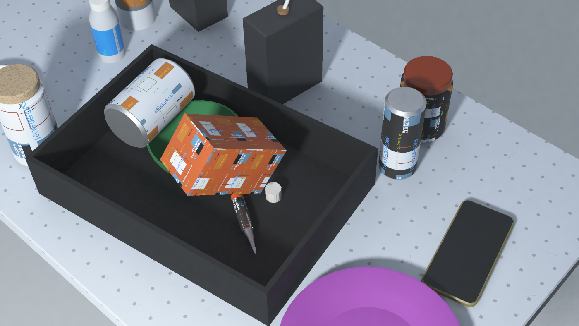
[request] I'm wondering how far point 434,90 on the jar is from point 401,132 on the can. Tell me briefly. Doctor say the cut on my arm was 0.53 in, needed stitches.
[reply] The distance is about 3.3 in.
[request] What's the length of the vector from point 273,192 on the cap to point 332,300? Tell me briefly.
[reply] It comes to 6.9 in.
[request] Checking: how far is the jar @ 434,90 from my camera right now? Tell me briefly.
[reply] It's about 43.9 in away.
